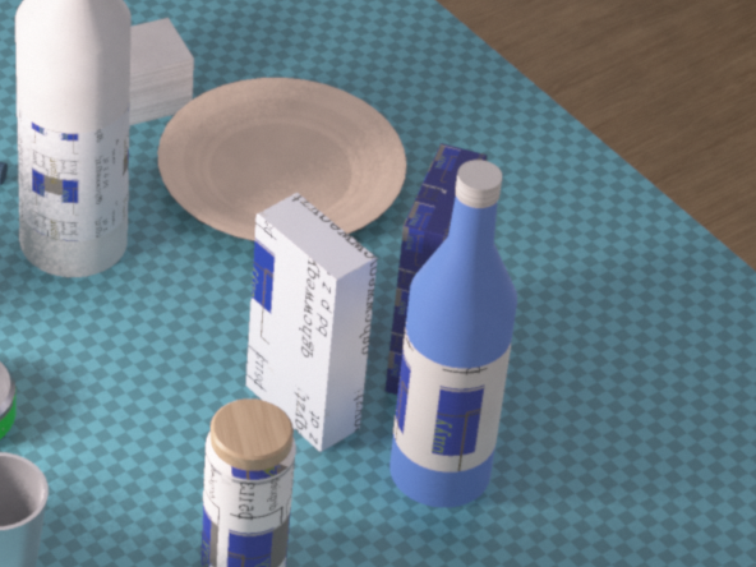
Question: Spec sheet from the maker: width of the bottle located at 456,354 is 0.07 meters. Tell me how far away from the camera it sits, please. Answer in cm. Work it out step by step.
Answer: Actual size = 7.0 cm, as given
Edges: (407, 327), (511, 339)
Size in the image = √((511 - 407)² + (339 - 327)²) = 105 px
Focal length ≈ 2790 px
Depth = focal length · actual size / size in the image = 2790 · 7.0 / 105 = 186.0 cm
